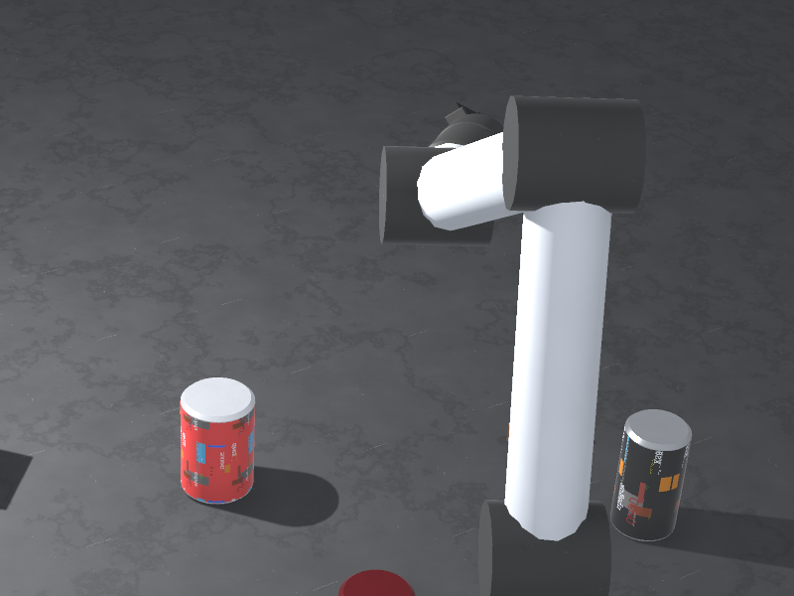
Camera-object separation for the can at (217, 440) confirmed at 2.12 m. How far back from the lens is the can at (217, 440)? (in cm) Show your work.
Depth ≈ 212.0 cm (your figure)
Answer: 212.0 cm
